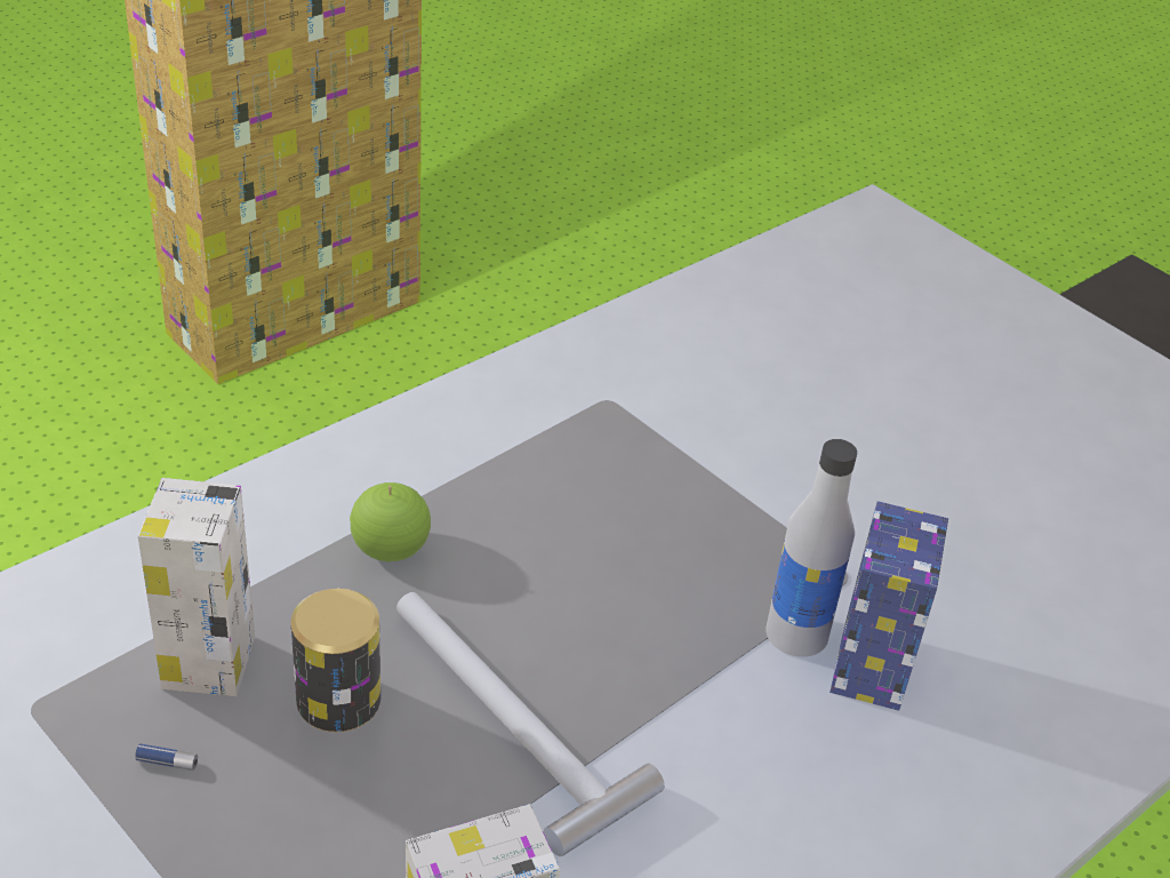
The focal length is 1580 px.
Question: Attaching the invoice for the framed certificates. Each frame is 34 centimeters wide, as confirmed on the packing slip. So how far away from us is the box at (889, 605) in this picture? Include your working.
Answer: Physical size ≈ 18.3 cm
Endpoints: (866, 701), (915, 510)
Size in pixels = √((915 - 866)² + (701 - 510)²) = 197 px
Depth = focal length × physical size / size in pixels = 1580 × 18.3 / 197 = 146.8 cm
